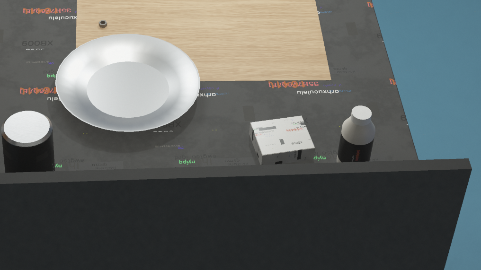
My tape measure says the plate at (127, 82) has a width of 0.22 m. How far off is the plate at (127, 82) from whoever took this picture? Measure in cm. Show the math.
Actual size: about 22.0 cm (your figure)
Edges: (56, 79), (199, 85)
Size in pixels = sqrt((199 - 56)^2 + (85 - 79)^2) = 143 px
Focal length: about 1220 px
Distance from the camera = focal length * actual size / size in pixels = 1220 * 22.0 / 143 = 187.7 cm
